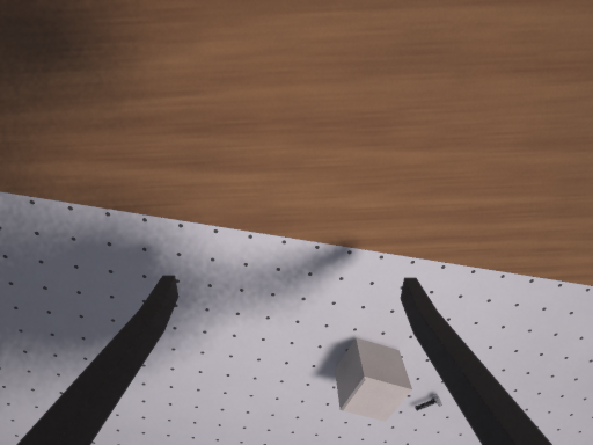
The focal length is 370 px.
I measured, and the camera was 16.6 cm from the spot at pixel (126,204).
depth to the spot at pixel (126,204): 16.6 cm
